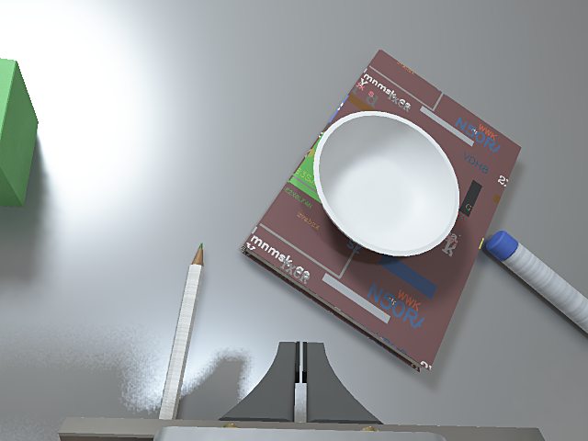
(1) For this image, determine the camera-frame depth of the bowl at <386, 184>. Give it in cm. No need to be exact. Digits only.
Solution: 30
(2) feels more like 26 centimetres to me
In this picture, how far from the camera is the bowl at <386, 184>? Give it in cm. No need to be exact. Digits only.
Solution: 30
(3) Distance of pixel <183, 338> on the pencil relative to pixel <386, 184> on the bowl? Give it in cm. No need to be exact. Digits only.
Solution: 15
